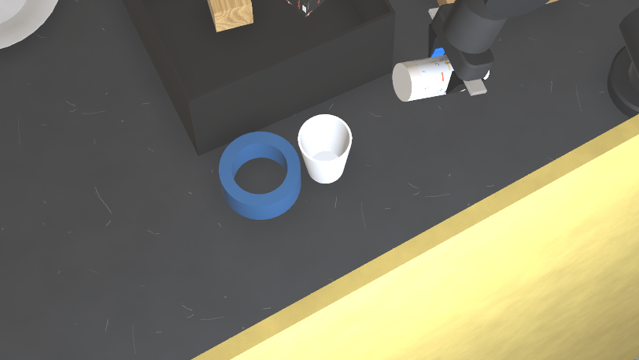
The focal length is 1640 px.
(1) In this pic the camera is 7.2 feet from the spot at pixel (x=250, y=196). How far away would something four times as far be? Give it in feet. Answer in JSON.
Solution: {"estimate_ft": 28.8}
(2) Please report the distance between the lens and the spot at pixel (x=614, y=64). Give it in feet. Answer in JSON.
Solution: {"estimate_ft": 7.5}
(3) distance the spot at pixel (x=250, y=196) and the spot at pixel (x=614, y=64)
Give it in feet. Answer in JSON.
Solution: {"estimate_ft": 1.8}
